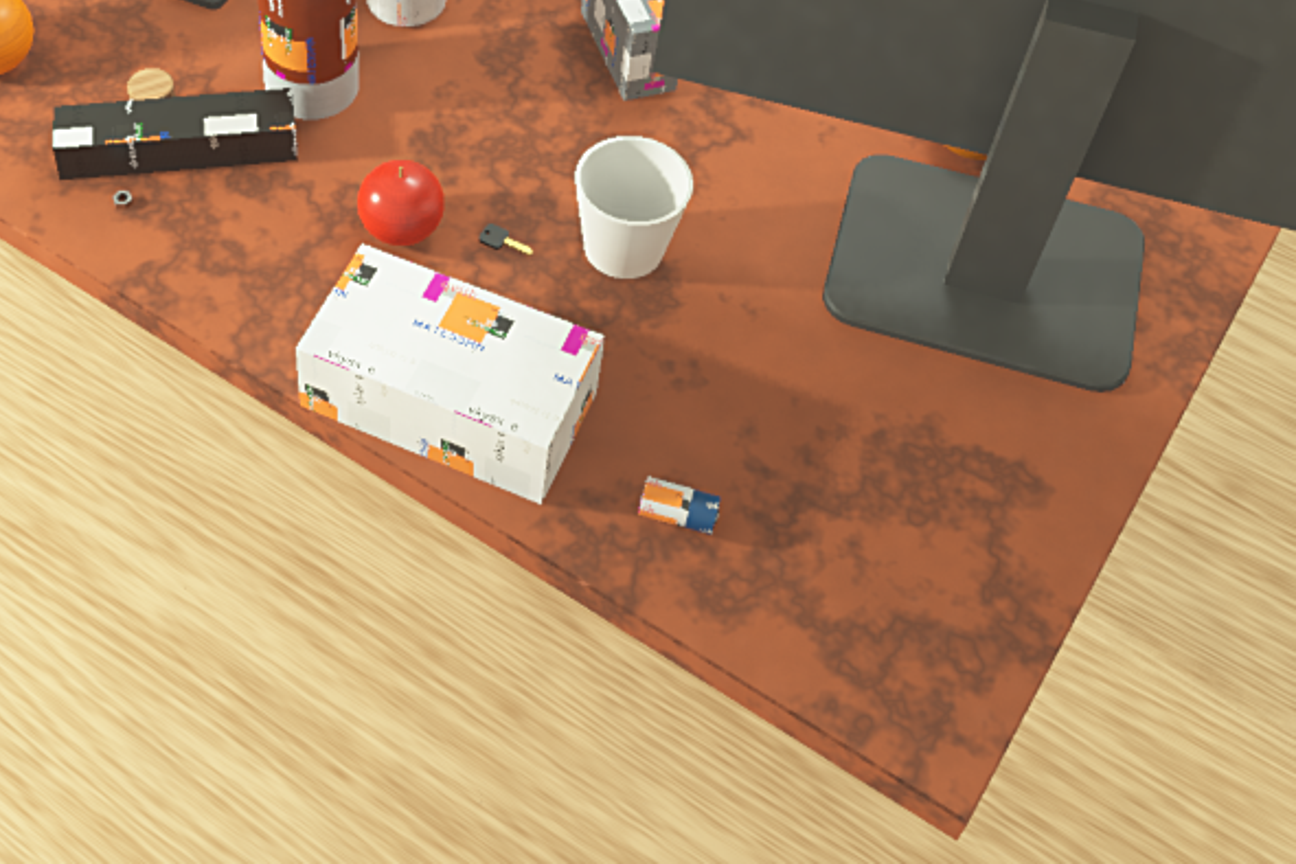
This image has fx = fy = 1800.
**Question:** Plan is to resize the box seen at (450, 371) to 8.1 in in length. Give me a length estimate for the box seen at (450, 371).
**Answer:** 7.4 in.

